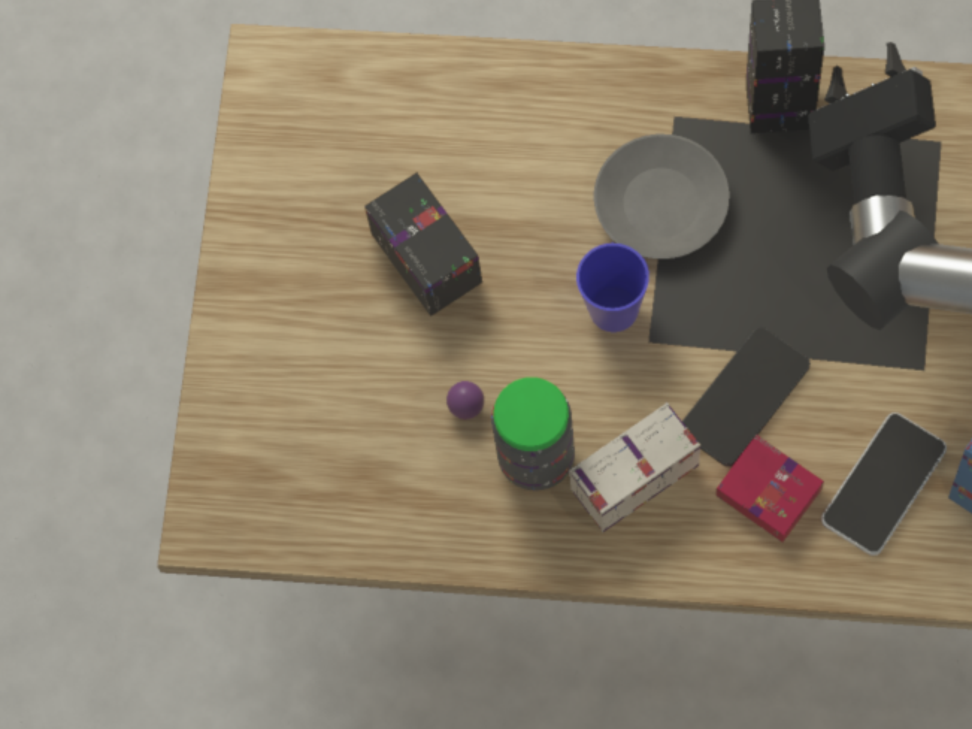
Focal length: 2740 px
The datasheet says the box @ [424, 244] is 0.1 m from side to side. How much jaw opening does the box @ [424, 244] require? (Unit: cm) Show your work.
True size ≈ 10.0 cm (given)
No estimate is needed, so the answer is 10.0 cm.
